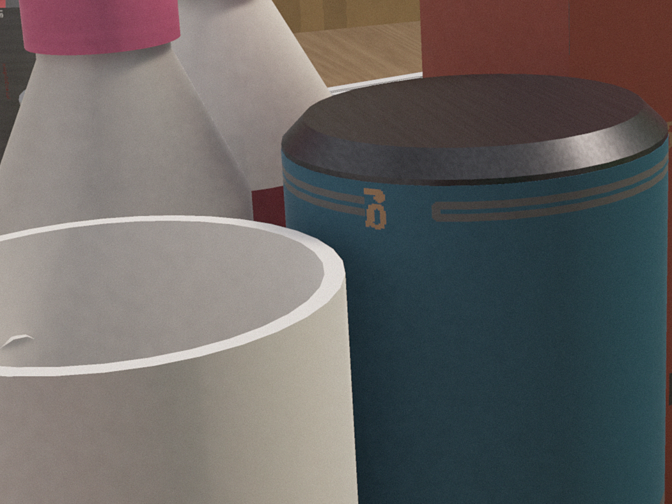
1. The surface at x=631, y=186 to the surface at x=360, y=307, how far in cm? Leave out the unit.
4.7
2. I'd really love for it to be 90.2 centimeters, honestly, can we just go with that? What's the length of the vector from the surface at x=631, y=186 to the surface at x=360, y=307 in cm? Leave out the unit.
4.7
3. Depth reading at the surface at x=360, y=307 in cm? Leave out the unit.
24.5
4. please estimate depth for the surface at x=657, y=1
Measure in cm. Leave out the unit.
29.3
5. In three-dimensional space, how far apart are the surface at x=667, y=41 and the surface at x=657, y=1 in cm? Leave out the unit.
0.8
